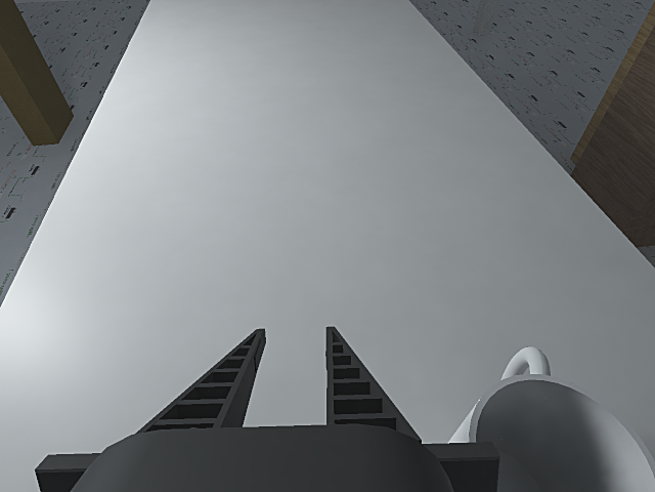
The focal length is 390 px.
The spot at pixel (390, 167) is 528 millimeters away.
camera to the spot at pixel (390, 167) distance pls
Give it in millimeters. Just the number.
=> 528
